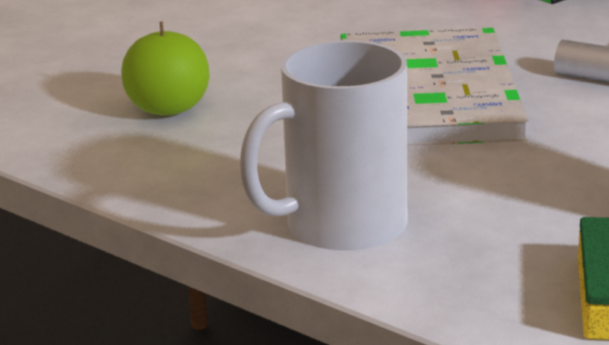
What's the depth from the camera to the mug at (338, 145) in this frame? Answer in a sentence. It's 85.2 cm away.
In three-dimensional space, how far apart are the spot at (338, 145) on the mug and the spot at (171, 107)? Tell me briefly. Around 22.7 cm.
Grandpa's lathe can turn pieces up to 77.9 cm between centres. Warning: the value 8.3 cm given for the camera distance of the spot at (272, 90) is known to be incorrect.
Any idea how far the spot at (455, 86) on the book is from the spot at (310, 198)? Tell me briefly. Around 22.6 cm, point to point.
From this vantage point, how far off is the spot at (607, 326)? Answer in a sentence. It's about 78.2 cm away.
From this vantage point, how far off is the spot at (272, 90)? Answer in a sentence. It's 110.3 cm away.
